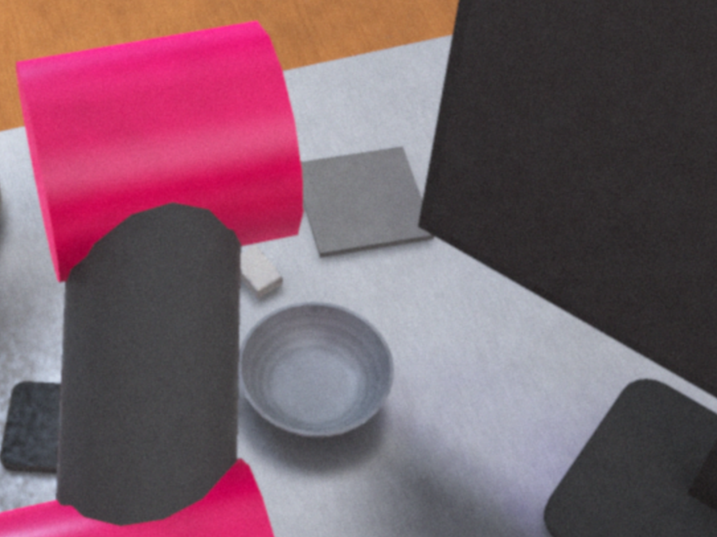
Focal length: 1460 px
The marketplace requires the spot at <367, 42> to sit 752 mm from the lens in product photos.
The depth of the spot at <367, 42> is 2429 mm.
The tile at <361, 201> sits 1276 mm from the camera.
